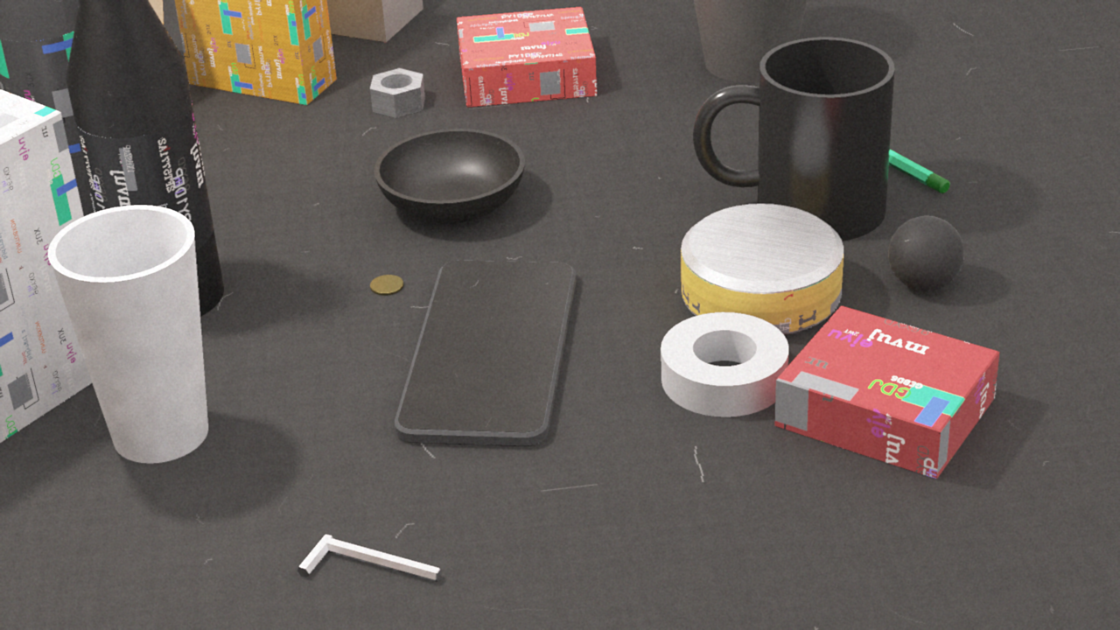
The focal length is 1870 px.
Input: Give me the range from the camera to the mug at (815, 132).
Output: Approx. 100.5 centimeters.
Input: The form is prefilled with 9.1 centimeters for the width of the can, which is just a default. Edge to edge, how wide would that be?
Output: Approx. 8.4 centimeters.
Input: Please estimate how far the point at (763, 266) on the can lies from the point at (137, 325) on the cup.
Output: Approx. 31.8 centimeters.
